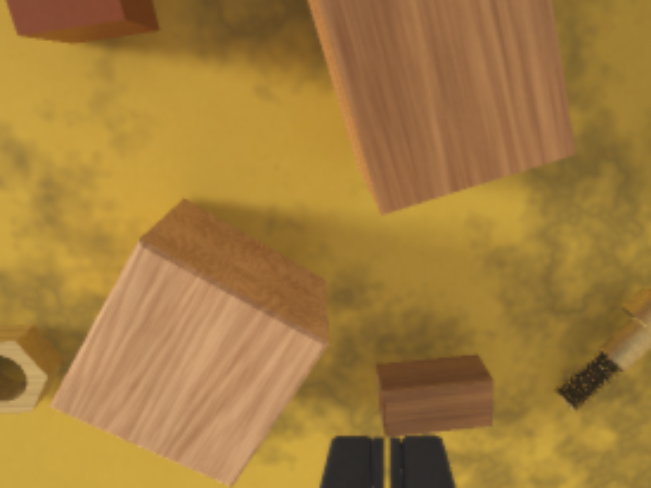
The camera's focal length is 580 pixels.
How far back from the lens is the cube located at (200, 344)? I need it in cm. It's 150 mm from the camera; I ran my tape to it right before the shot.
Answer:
15 centimetres
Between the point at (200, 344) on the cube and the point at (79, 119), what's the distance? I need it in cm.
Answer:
8.5 centimetres
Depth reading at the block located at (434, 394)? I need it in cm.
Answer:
19.1 centimetres
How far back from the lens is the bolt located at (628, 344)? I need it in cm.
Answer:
19.3 centimetres
